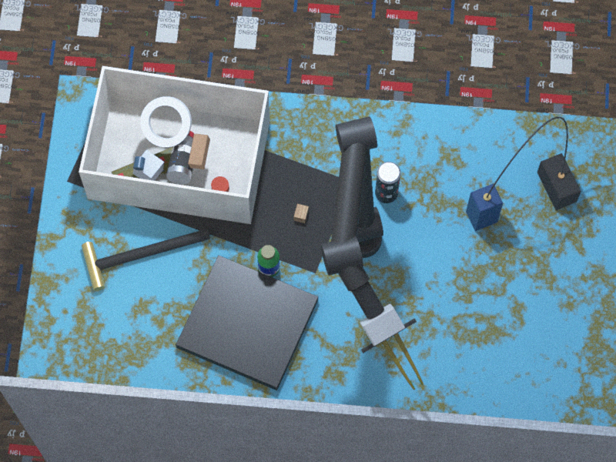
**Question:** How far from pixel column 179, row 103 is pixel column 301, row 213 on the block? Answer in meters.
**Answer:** approximately 0.37 metres

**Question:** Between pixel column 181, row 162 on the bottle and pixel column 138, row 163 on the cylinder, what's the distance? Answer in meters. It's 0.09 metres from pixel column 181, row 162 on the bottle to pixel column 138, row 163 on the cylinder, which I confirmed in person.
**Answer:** 0.09 metres

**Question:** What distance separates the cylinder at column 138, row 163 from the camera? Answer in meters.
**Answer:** approximately 3.77 metres

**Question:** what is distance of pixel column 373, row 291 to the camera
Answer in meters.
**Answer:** approximately 3.47 metres

